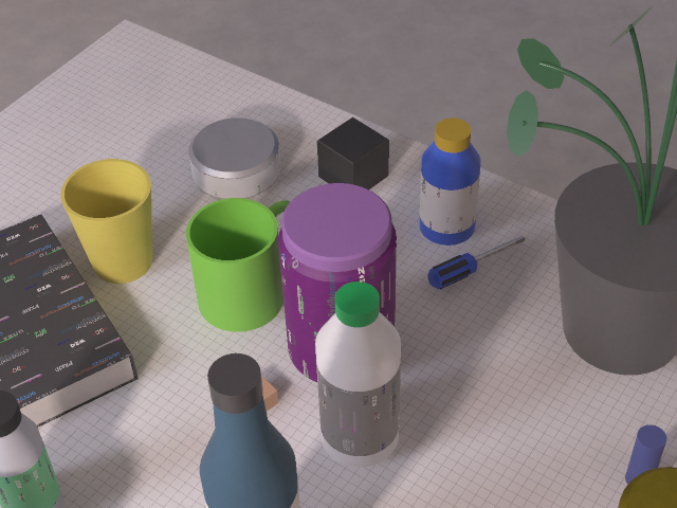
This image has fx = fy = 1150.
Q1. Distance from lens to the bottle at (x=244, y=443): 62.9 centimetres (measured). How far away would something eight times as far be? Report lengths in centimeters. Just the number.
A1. 503.2

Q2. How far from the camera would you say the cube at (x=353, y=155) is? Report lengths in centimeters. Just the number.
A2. 98.3

